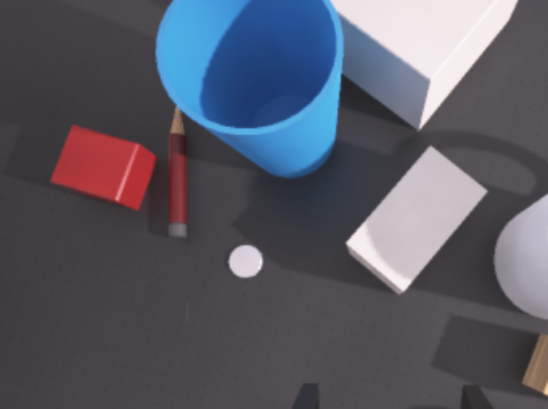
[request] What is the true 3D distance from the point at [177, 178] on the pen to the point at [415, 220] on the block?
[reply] Around 15.8 centimeters.
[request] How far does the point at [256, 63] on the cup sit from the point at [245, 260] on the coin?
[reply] ~12.1 centimeters
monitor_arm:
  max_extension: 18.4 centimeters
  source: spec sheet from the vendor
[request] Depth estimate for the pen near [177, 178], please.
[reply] It's about 29.5 centimeters away.
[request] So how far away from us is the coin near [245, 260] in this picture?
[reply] Approximately 27.9 centimeters.
